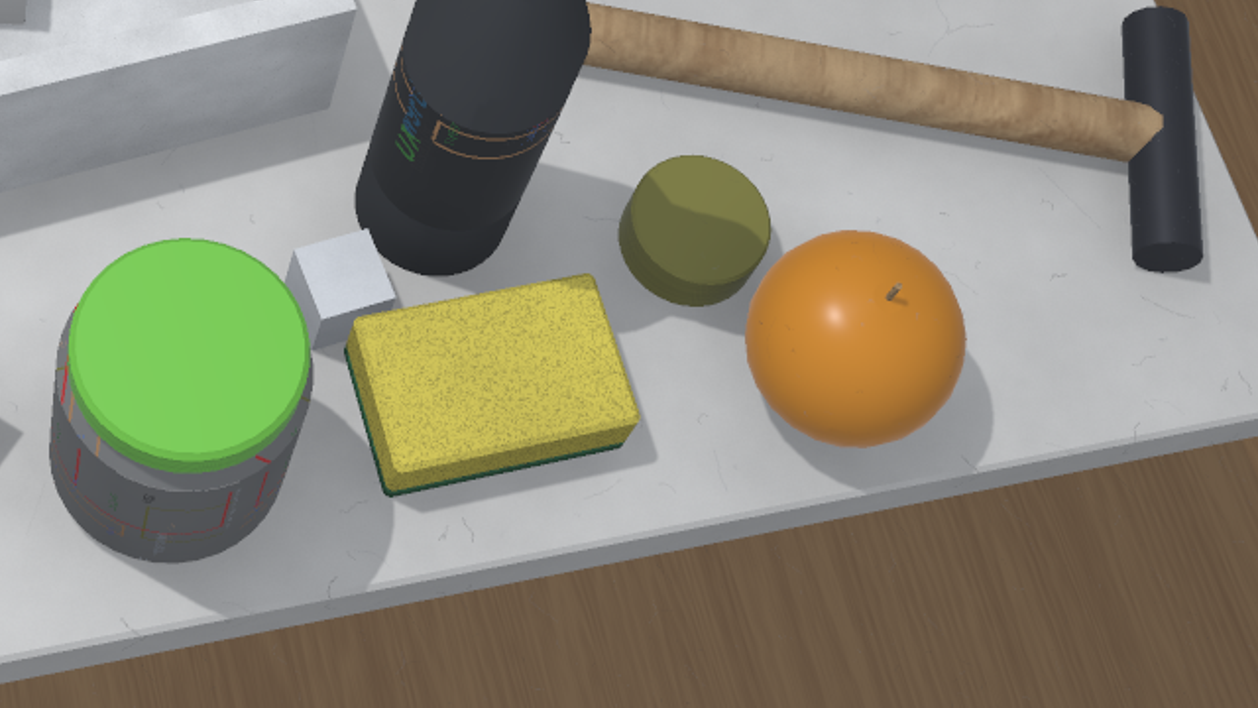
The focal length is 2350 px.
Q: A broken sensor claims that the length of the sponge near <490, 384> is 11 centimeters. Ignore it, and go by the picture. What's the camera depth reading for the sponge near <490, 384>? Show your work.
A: Actual size ≈ 9.7 cm
Edge pixels: (360, 410), (619, 354)
Apparent size = √((619 - 360)² + (410 - 354)²) = 265 px
Depth = focal length × actual size / apparent size = 2350 × 9.7 / 265 = 86.0 cm
